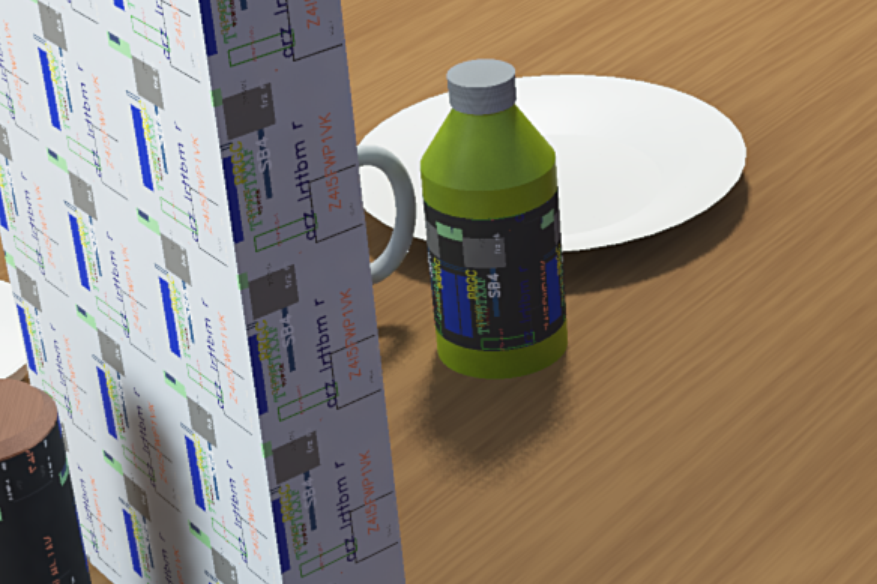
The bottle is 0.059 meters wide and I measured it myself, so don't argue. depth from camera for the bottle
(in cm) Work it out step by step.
True size = 5.9 cm (given)
Edges: (426, 225), (559, 212)
Size in the image = √((559 − 426)² + (225 − 212)²) = 134 px
Focal length ≈ 2300 px
Depth = focal length × true size ÷ size in the image = 2300 × 5.9 ÷ 134 = 101.3 cm
